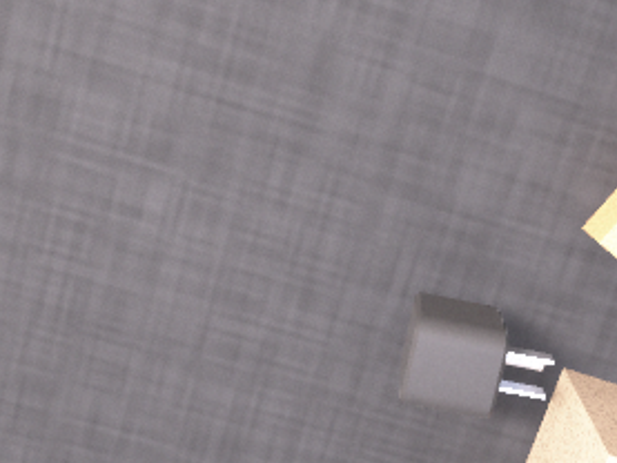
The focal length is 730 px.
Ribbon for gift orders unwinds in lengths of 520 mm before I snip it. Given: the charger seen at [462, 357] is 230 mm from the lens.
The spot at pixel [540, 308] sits 262 mm from the camera.
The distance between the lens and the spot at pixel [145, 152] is 270 mm.
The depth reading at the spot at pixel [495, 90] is 248 mm.
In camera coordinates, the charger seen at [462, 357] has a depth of 230 mm.
